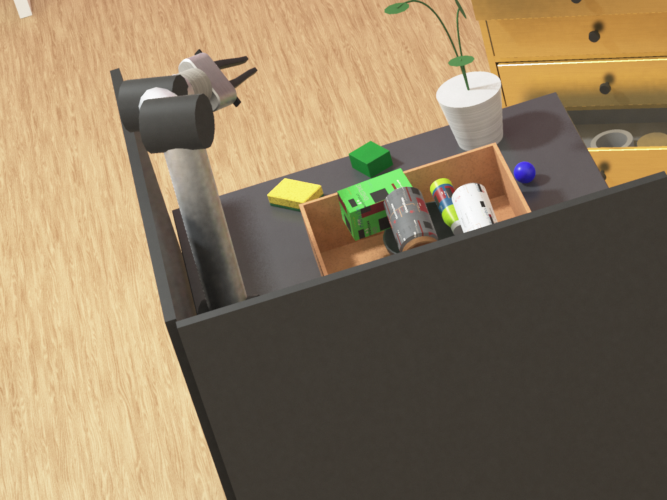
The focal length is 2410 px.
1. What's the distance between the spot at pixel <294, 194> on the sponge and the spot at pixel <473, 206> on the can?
0.52 meters.
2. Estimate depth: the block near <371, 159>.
4.9 meters.
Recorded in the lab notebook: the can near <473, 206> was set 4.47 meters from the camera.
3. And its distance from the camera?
4.47 meters.
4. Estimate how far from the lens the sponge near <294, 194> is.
4.87 meters.
